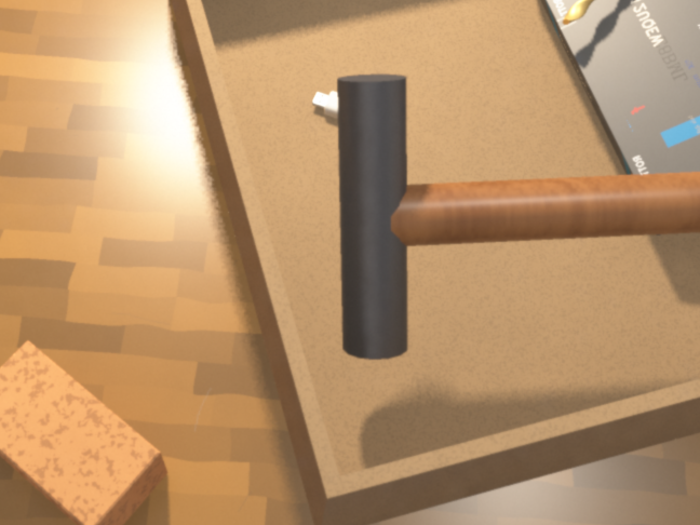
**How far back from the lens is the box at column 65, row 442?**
That's 391 millimeters.

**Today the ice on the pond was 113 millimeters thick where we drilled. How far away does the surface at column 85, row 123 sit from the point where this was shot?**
Close to 493 millimeters.

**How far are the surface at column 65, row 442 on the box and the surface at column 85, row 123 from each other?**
My estimate is 174 millimeters.

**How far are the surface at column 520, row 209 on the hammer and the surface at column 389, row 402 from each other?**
About 106 millimeters apart.

